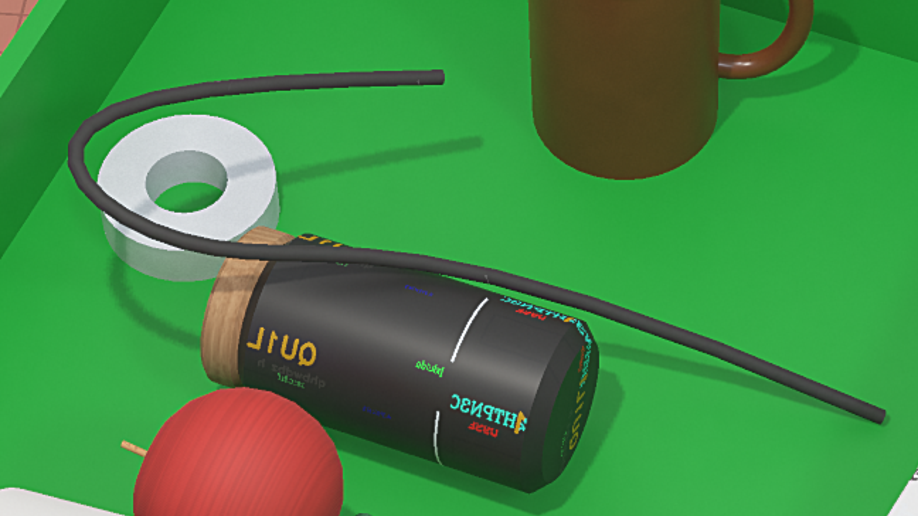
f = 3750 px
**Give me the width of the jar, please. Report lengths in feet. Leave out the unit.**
0.2

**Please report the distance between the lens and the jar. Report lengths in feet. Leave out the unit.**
4.4

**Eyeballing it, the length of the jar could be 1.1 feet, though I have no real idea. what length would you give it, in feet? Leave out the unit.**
0.5

